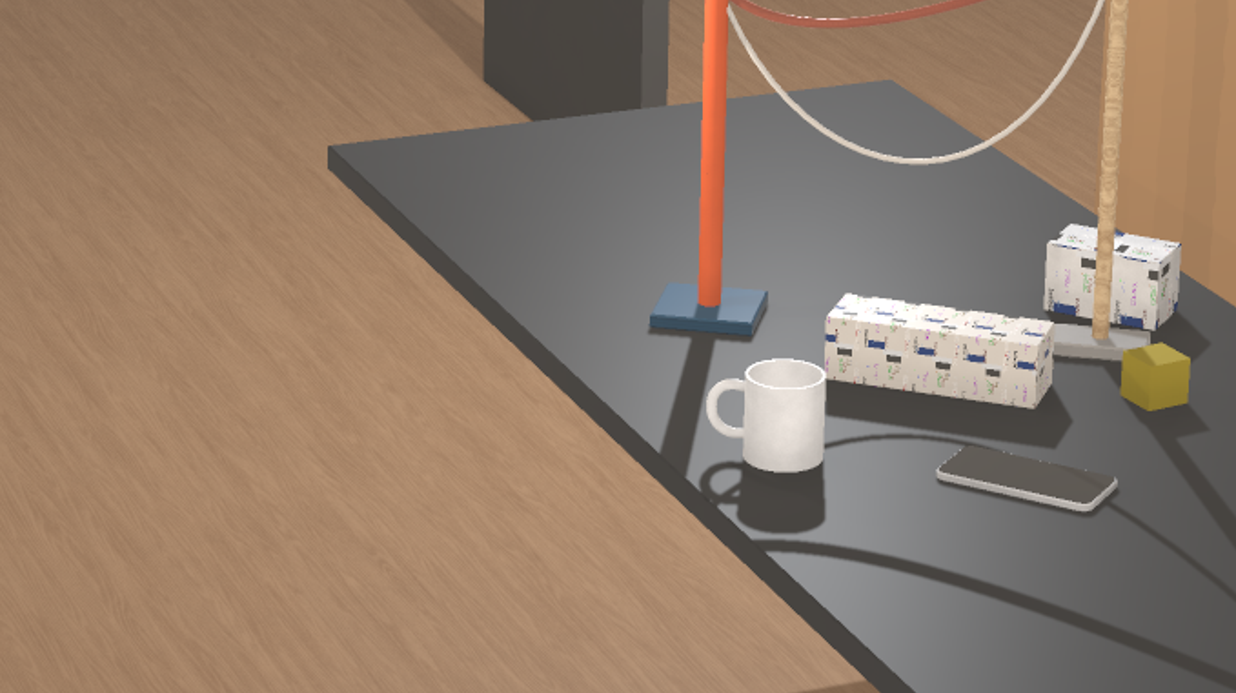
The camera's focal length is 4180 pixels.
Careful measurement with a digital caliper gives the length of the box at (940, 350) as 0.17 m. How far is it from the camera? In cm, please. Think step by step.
Actual size = 17.0 cm (given)
Edges: (824, 334), (1051, 366)
Size in the image = √((1051 - 824)² + (366 - 334)²) = 229 px
Depth = focal length · actual size / size in the image = 4180 · 17.0 / 229 = 310.3 cm
